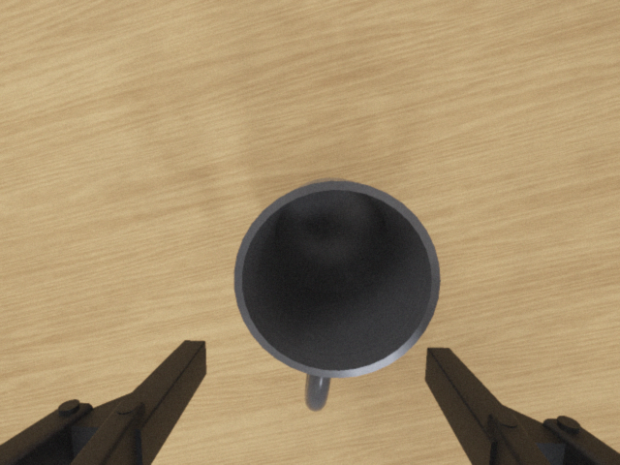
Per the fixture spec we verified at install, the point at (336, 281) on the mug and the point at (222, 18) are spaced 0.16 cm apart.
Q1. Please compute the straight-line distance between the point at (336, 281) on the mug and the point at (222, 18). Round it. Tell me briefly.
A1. 0.16 cm can't be right. It looks like about 0.16 m.

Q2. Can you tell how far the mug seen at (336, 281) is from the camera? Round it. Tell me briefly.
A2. Around 0.2 m.

